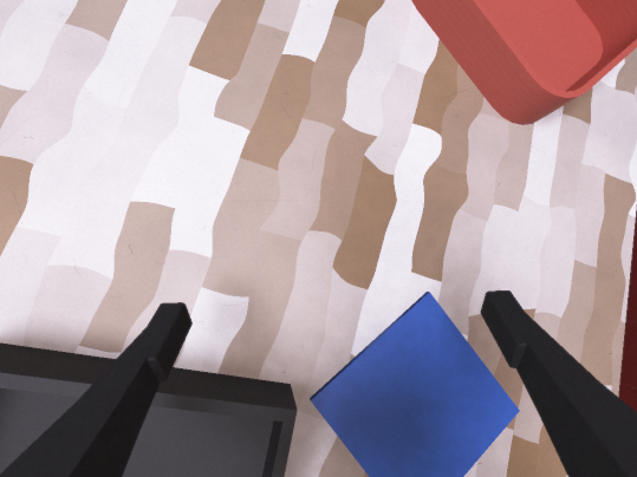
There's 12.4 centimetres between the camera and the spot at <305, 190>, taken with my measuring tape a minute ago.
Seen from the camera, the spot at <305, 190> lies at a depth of 12.4 centimetres.
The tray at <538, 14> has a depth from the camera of 15.2 centimetres.
